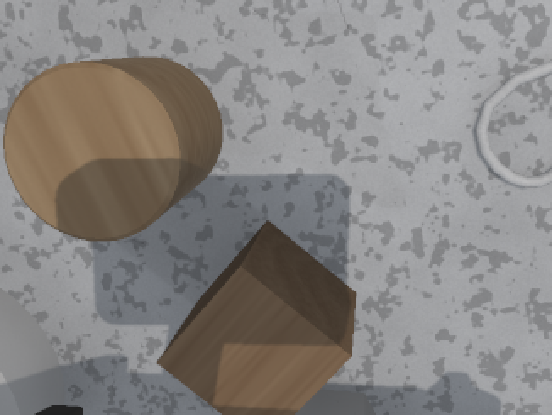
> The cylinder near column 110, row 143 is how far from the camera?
0.14 m.
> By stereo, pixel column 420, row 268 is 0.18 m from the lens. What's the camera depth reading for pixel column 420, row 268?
0.18 m.
